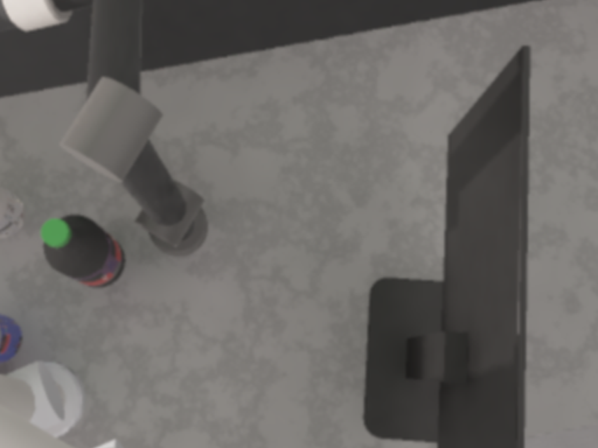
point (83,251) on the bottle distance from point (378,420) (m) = 0.476
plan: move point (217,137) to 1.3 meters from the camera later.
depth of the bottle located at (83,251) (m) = 1.113
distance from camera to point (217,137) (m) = 1.368
